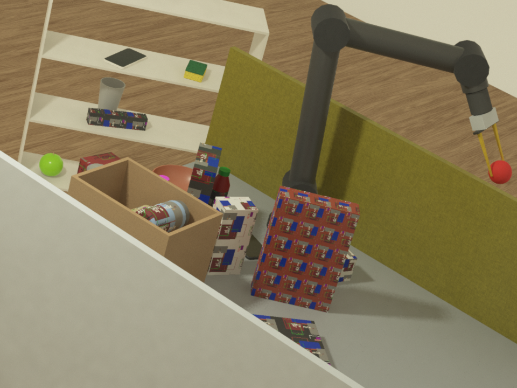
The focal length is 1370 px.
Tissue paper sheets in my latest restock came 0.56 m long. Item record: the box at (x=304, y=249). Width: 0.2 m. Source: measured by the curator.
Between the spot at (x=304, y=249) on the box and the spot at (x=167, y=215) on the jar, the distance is 0.35 m.
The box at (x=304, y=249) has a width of 0.2 m.
